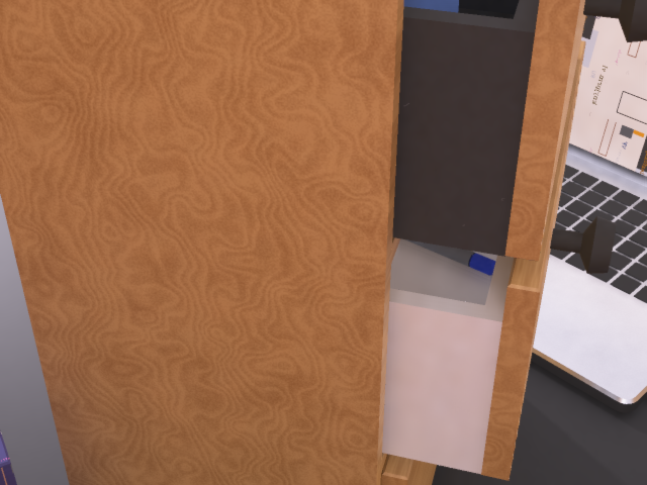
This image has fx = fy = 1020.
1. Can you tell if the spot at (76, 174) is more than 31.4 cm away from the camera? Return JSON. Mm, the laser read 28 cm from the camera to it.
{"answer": false}
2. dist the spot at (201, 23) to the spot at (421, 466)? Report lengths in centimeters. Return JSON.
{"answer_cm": 19.5}
